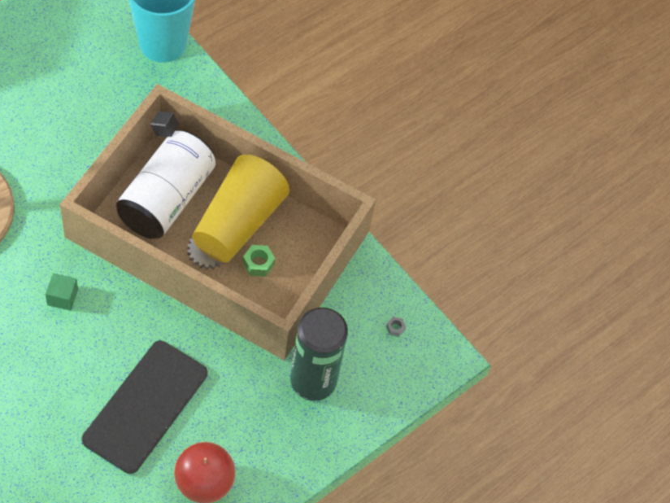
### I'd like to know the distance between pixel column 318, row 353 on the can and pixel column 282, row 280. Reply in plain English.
Straight-line distance, pixel column 318, row 353 on the can to pixel column 282, row 280: 0.2 m.

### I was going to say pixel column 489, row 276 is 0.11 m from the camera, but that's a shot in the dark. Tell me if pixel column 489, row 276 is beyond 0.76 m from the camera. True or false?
True.

